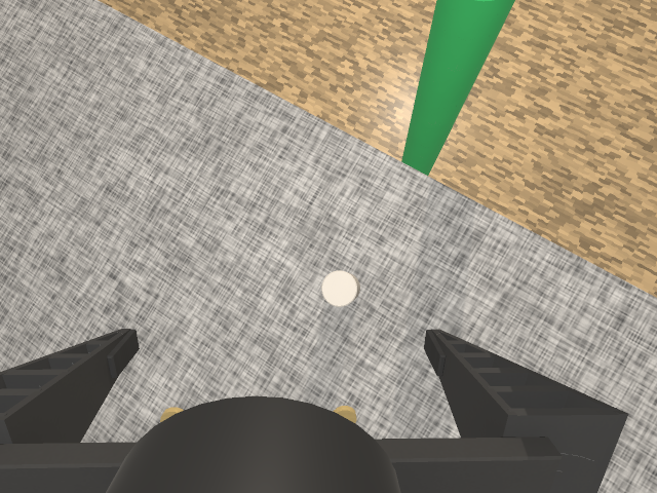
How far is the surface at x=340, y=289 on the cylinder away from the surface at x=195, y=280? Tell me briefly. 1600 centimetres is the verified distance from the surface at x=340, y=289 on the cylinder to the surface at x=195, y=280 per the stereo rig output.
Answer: About 18.8 centimetres, going by the photo. Is 1600 centimetres a typo?
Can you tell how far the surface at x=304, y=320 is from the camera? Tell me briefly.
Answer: It's 38.6 centimetres away.
